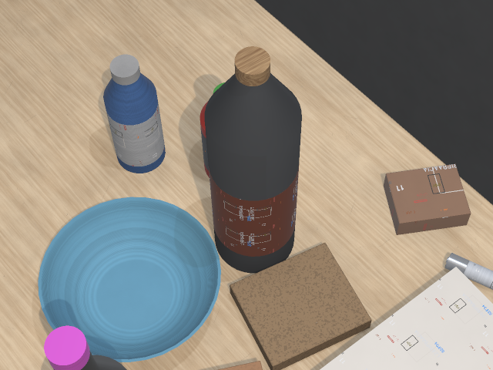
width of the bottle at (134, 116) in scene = 55 mm
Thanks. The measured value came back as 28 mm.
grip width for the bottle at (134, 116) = 28 mm
